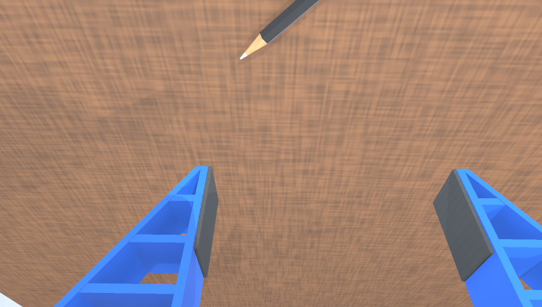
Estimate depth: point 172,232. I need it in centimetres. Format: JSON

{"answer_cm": 10.1}

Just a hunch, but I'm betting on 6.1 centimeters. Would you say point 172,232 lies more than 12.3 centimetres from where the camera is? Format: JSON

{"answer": false}

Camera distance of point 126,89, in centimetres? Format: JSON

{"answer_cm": 24.9}

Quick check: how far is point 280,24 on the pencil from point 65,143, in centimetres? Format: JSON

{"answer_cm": 21.4}

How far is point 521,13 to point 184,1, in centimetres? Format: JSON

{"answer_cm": 19.7}

